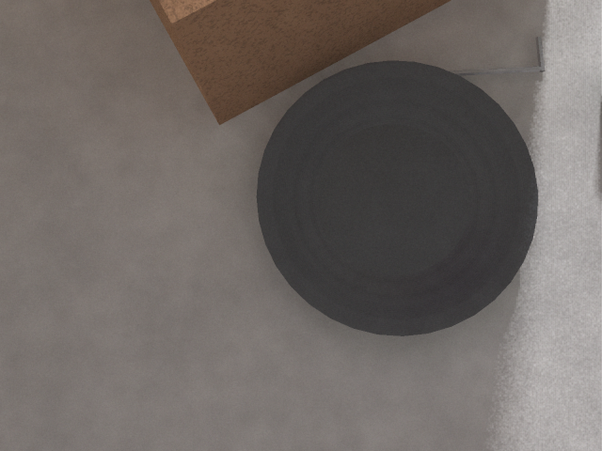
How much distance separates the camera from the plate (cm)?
47.9cm

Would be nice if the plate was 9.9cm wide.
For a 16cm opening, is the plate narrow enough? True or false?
false

